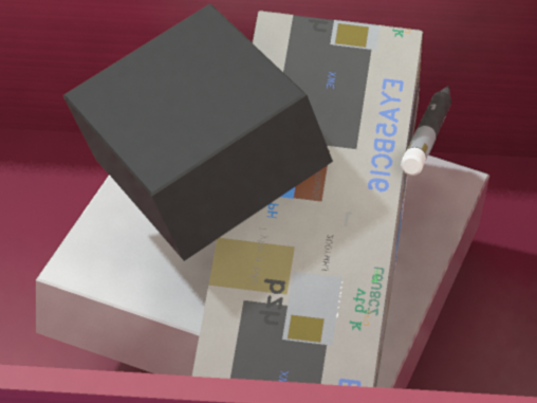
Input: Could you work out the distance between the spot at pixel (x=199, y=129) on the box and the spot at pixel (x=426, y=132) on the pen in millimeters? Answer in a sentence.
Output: From the spot at pixel (x=199, y=129) on the box to the spot at pixel (x=426, y=132) on the pen it is 97 millimeters.
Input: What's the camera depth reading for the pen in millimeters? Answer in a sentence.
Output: Along the camera's viewing axis, the pen is 766 millimeters out.
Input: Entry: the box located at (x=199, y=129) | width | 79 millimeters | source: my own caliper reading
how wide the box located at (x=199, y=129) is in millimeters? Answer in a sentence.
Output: Measured across, the box located at (x=199, y=129) comes to 79 millimeters.
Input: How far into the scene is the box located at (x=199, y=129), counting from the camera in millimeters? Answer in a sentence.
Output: The range from the camera to the box located at (x=199, y=129) is 715 millimeters.
